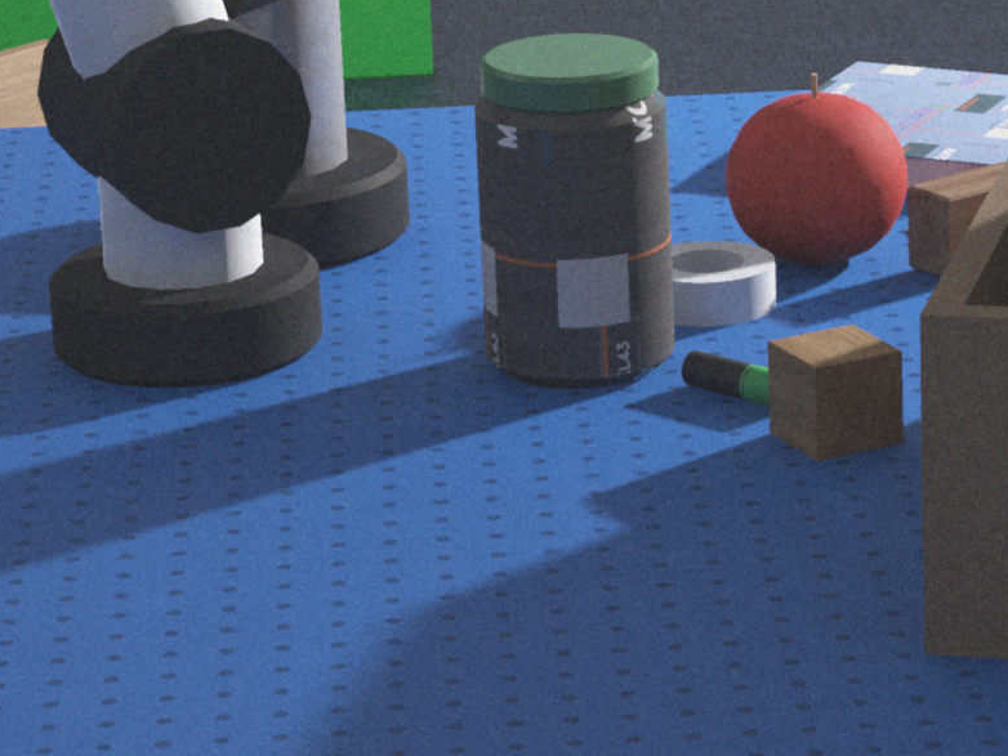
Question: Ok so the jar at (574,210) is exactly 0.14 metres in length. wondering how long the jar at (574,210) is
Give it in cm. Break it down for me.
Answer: Actual size = 14.0 cm (from the question)
Answer: 14.0 cm
